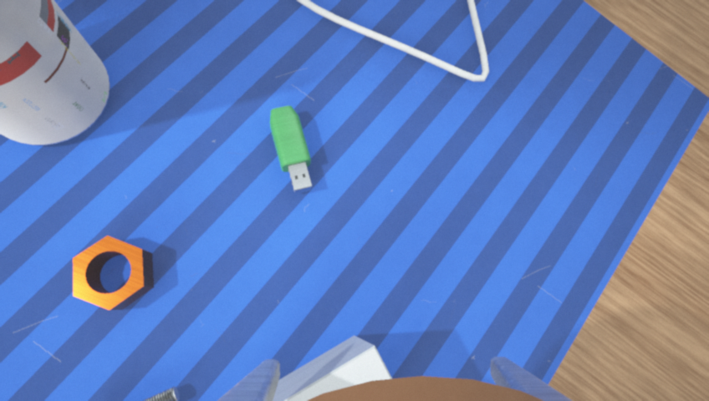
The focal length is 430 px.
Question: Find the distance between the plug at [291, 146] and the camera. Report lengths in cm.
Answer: ~19.3 centimetres.

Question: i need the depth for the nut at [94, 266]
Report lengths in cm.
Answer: ~17.4 centimetres.

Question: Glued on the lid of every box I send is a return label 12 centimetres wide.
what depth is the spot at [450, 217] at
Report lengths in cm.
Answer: ~20.9 centimetres.

